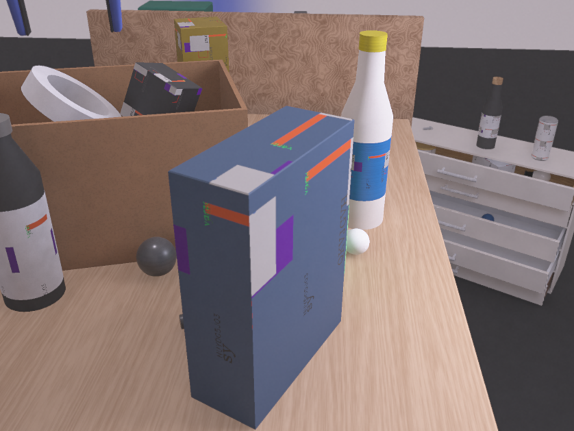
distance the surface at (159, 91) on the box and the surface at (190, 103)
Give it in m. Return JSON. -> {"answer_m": 0.039}
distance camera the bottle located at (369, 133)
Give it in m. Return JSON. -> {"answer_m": 0.653}
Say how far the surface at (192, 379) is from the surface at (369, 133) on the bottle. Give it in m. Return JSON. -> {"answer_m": 0.337}
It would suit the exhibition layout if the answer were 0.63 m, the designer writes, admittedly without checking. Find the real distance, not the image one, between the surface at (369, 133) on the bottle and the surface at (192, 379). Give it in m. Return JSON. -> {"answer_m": 0.337}
